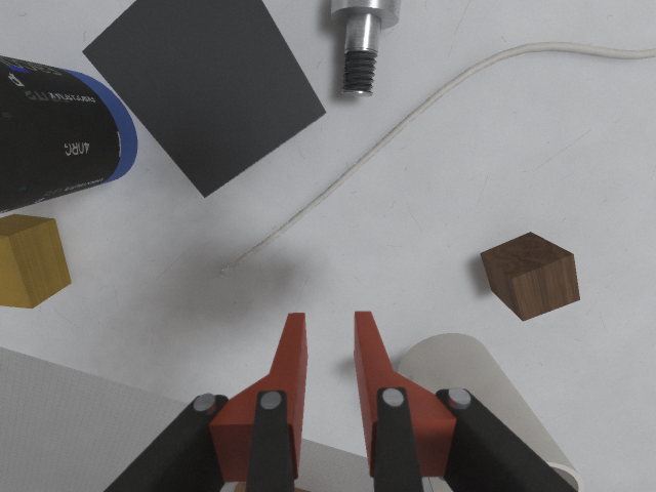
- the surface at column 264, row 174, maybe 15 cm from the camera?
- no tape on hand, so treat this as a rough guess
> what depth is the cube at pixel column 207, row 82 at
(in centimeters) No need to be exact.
10 cm
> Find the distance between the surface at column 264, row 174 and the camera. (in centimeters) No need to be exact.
17 cm
